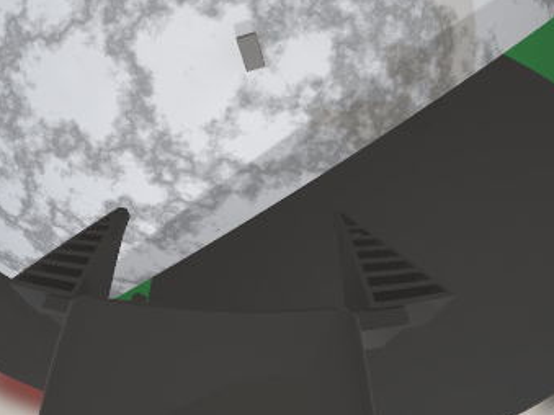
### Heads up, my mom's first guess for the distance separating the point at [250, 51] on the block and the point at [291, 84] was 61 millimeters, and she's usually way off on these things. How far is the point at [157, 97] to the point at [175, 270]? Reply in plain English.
Straight line: 940 millimeters.

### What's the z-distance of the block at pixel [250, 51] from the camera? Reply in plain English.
I'd say 308 millimeters.

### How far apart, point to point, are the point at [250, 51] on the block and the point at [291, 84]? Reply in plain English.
About 75 millimeters apart.

